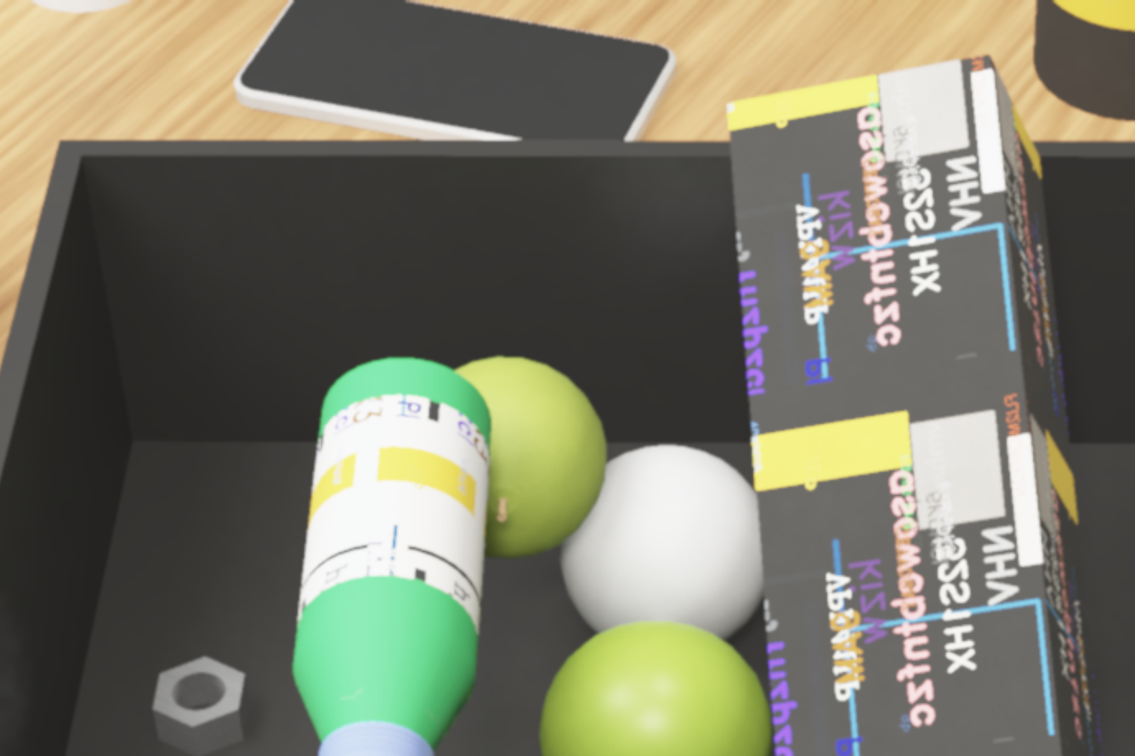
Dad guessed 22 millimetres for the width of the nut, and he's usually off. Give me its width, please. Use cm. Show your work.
Depth ≈ 105.3 cm
Edges: (155, 714), (248, 699)
Apparent size = √((248 - 155)² + (714 - 699)²) = 94 px
Focal length ≈ 3510 px
Real size = depth · apparent size / focal length = 105.3 · 94 / 3510 = 2.8 cm
